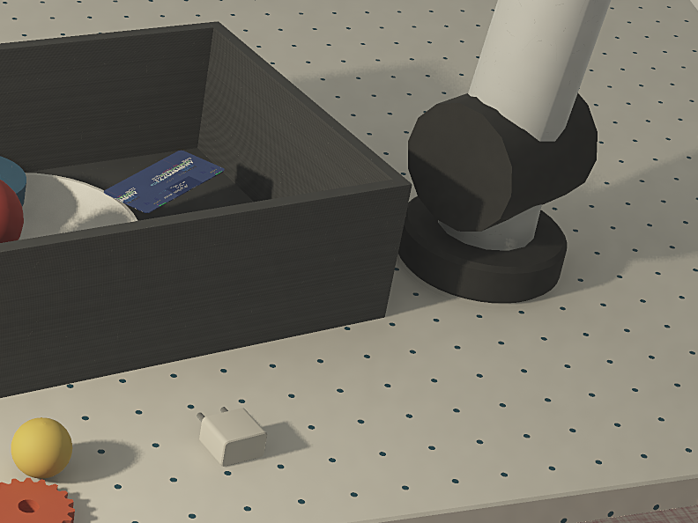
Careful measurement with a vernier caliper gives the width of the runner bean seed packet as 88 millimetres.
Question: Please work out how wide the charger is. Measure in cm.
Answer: 4.3

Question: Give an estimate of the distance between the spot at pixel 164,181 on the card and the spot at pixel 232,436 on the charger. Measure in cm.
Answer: 30.3

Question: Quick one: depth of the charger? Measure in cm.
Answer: 122.9

